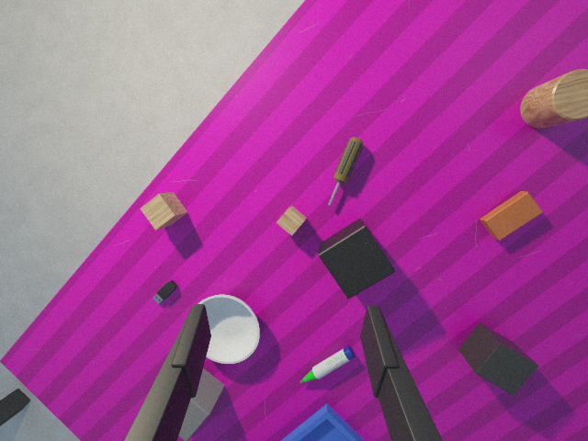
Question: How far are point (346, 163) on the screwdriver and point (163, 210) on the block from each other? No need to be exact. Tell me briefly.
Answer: roughly 23 cm

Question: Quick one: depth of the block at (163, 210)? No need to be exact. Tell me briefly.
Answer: It's roughly 37 cm from the lens.

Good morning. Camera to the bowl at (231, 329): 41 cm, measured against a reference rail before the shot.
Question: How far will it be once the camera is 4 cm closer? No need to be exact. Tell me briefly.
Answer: That comes to 37 cm.

